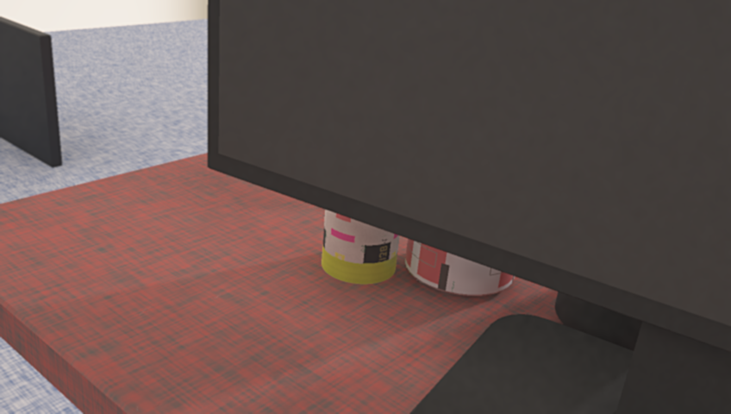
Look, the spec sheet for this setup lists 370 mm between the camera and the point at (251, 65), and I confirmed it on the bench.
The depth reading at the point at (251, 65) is 370 mm.
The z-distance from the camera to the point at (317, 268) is 472 mm.
